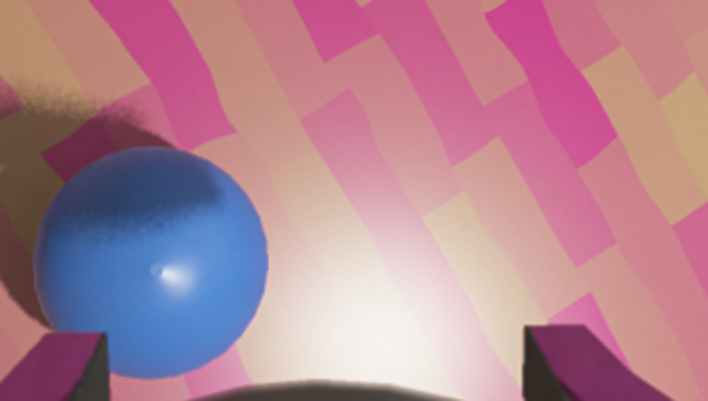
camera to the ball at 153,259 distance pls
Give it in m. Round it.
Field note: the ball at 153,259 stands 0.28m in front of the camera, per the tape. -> 0.28m
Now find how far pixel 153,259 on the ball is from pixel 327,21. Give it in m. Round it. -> 0.12m
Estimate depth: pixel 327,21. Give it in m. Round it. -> 0.36m
